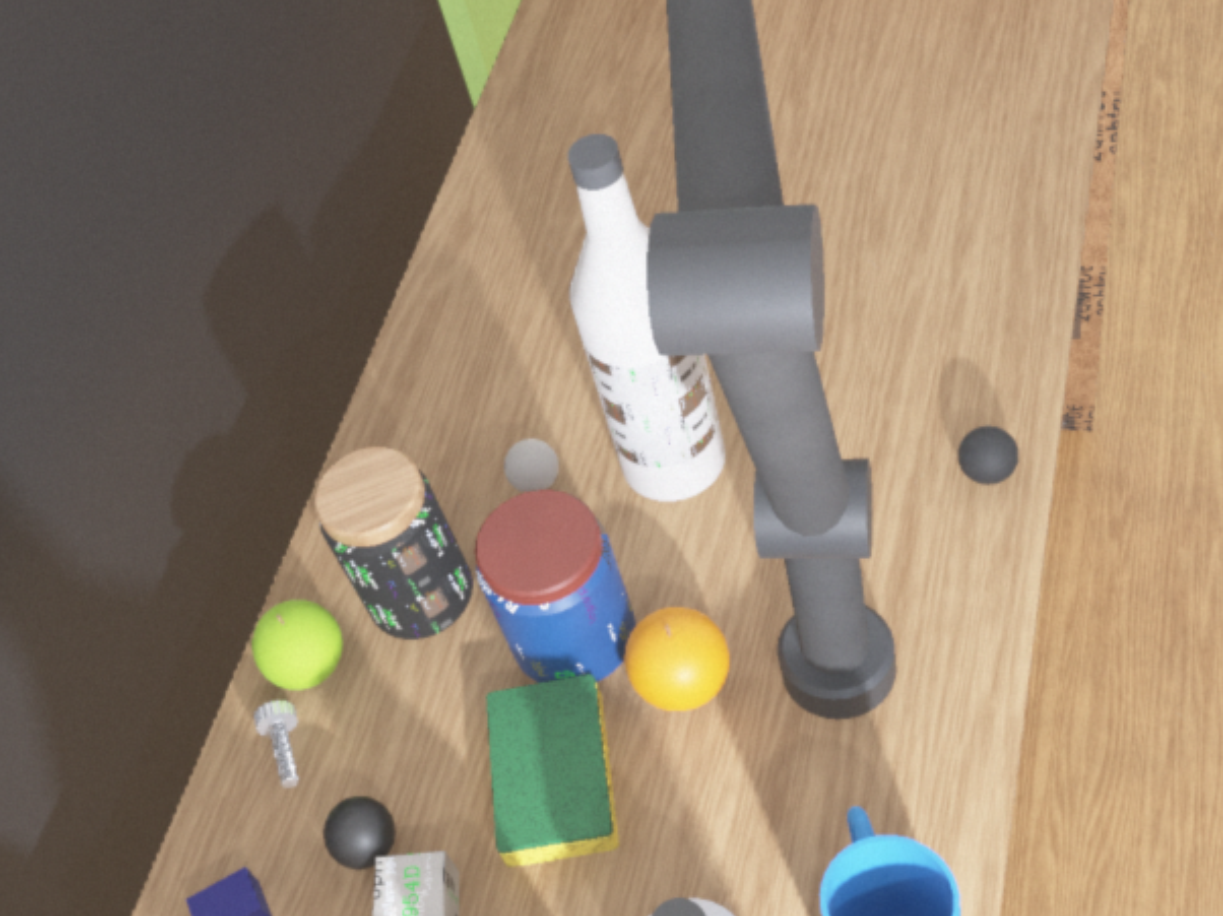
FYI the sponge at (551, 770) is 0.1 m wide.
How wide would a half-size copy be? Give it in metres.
0.05

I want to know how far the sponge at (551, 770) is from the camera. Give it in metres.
1.356

